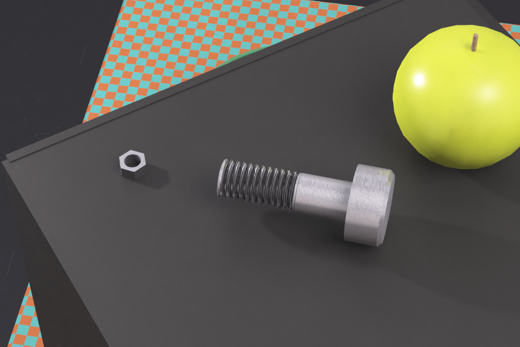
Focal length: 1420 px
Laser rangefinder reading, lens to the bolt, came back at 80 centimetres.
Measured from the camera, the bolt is 80 centimetres away.
